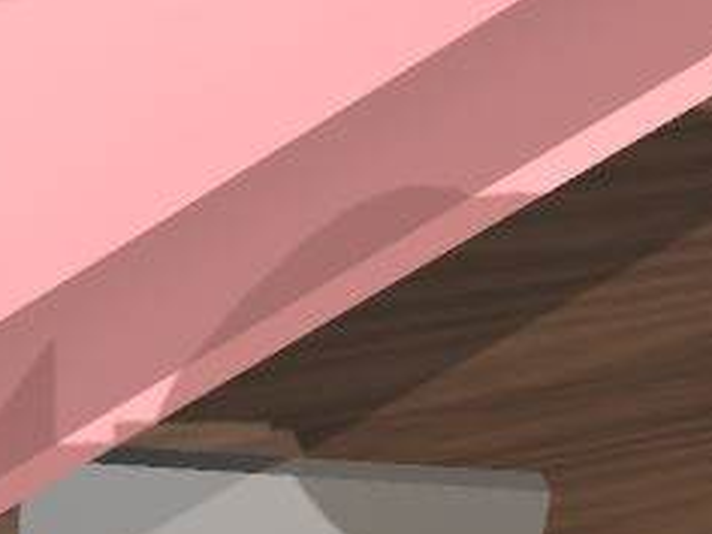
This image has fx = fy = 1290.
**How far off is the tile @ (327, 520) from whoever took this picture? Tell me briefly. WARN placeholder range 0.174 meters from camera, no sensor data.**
0.198 meters.

